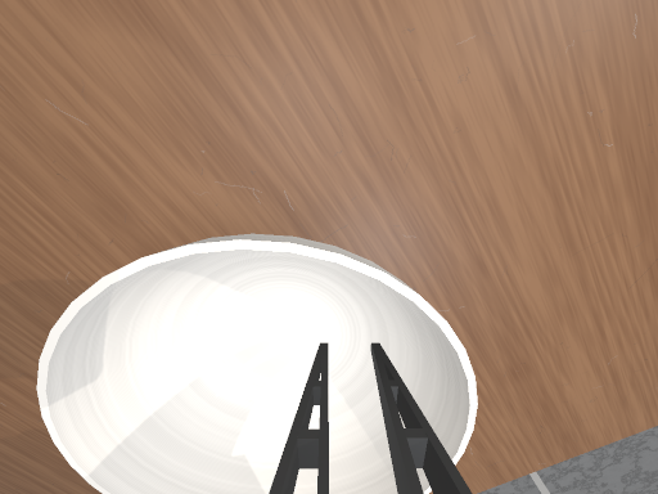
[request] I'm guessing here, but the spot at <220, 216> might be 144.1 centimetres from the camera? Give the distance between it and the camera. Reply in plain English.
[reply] I'd estimate 13.7 centimetres.
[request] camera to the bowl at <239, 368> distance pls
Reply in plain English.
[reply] Somewhere near 16.9 centimetres.
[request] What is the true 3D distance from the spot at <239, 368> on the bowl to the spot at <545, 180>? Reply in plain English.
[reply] Approximately 20.3 centimetres.
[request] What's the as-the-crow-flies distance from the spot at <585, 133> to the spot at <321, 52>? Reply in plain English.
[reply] The distance is about 12.9 centimetres.
